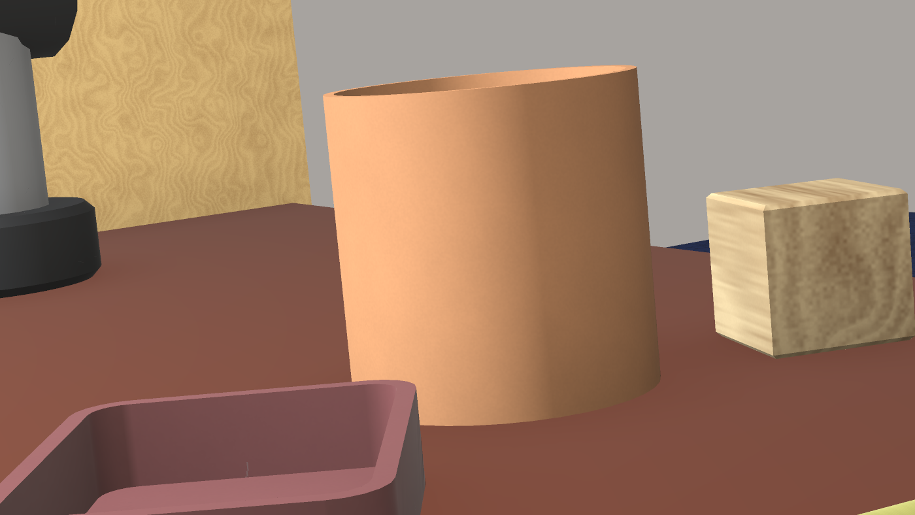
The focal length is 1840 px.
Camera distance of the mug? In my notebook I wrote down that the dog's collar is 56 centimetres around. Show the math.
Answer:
Actual size ≈ 8.6 cm
Opposite edges: (340, 262), (649, 234)
Size in pixels = √((649 - 340)² + (262 - 234)²) = 310 px
Depth = focal length × actual size / size in pixels = 1840 × 8.6 / 310 = 51.0 cm
